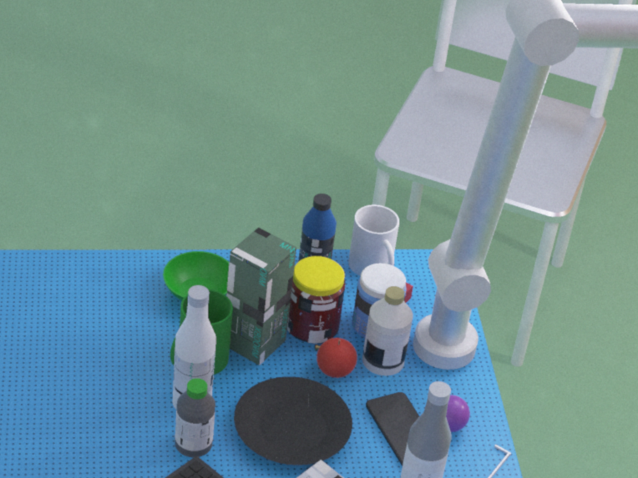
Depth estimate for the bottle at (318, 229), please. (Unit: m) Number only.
2.57
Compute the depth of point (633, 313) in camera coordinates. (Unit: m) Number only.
3.77
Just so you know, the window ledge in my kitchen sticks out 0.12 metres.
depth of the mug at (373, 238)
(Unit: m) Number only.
2.61
